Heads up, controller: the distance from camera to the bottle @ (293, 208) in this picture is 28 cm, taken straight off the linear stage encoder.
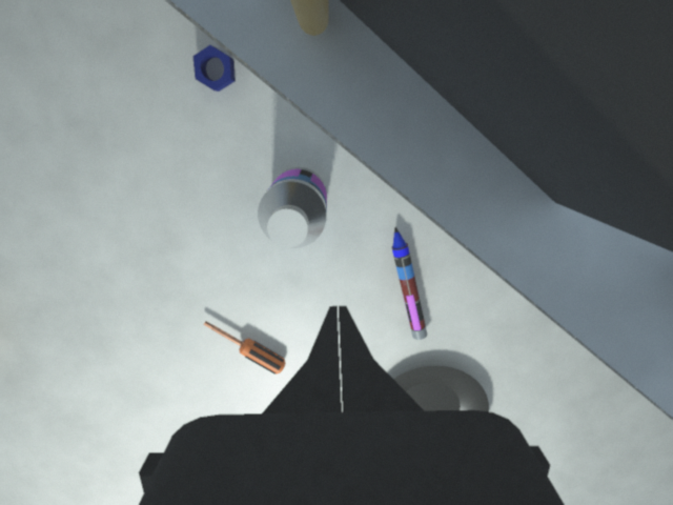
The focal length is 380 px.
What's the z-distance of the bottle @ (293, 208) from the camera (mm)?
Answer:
280 millimetres
